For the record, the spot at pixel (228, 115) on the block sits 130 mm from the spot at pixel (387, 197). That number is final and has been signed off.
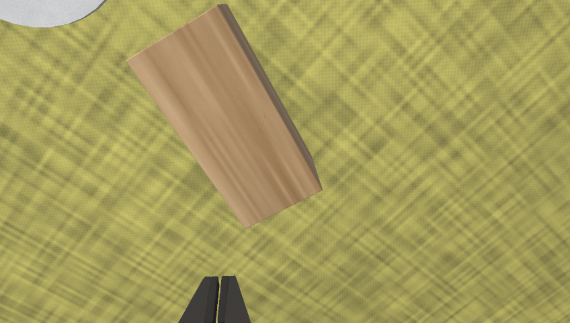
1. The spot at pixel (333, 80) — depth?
212 mm
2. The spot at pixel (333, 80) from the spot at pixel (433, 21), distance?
62 mm
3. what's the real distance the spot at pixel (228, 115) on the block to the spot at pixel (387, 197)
130 mm
